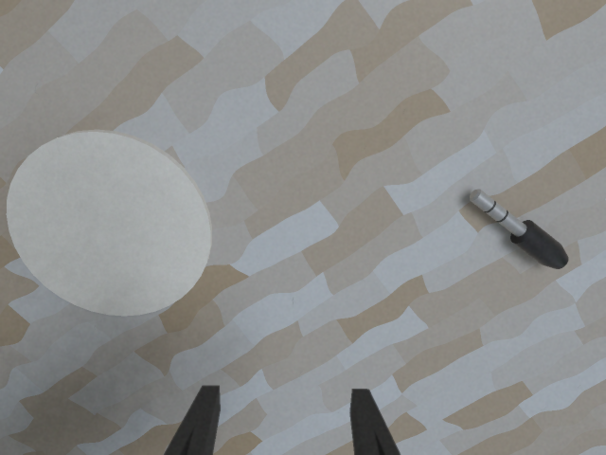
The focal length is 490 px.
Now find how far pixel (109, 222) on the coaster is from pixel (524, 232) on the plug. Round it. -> roughly 18 cm
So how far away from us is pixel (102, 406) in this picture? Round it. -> roughly 26 cm
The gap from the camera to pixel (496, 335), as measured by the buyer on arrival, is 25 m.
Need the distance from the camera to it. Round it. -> 25 m can't be right. It looks like about 25 cm.
